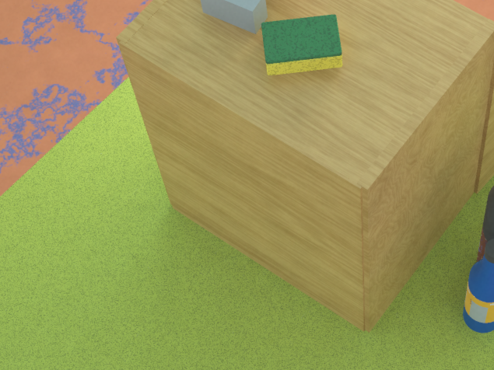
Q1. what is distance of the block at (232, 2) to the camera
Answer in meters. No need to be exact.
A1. approx. 1.4 metres

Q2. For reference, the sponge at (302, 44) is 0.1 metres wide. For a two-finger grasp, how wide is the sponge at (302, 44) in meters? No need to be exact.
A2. 0.1 metres

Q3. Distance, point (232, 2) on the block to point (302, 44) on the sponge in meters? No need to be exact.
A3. approx. 0.1 metres

